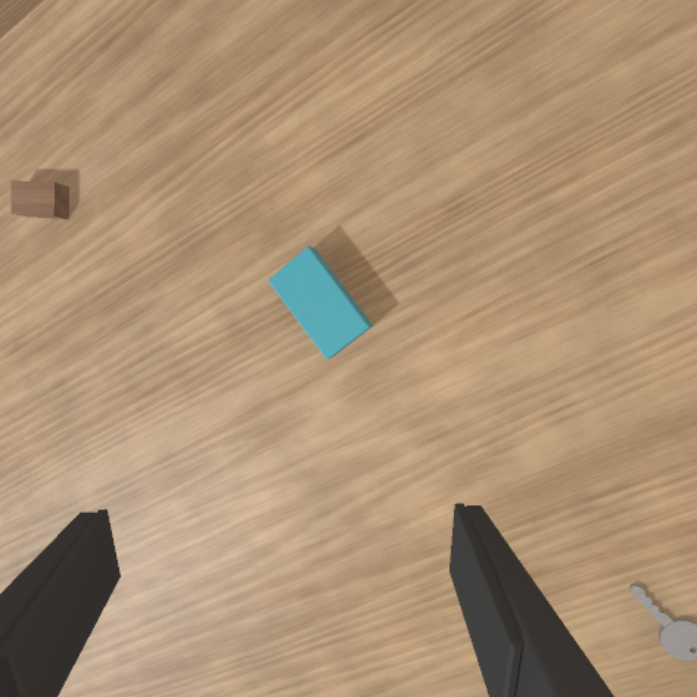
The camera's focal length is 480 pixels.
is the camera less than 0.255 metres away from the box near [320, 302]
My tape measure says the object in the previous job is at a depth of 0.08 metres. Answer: Nope.
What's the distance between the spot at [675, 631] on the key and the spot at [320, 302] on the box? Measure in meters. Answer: About 0.312 metres.
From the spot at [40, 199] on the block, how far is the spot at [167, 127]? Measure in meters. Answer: About 0.116 metres.
